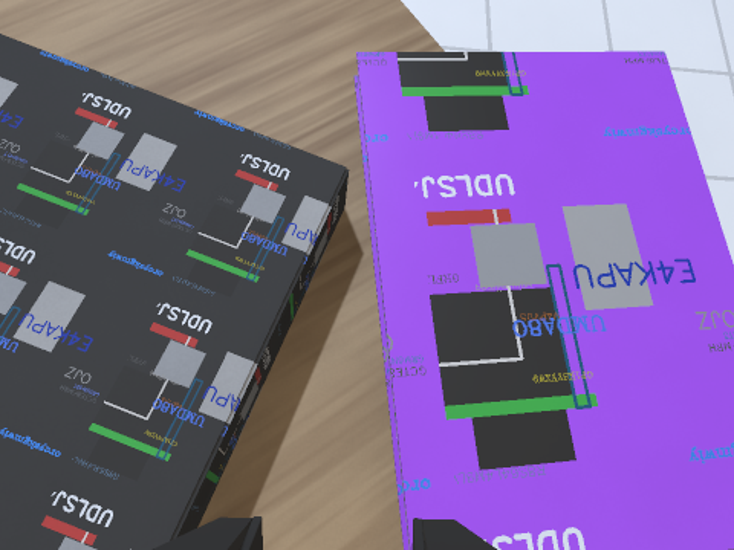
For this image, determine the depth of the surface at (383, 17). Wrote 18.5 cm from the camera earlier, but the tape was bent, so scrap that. Looks like 26.4 cm.
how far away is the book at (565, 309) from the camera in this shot Somewhere near 20.8 cm.
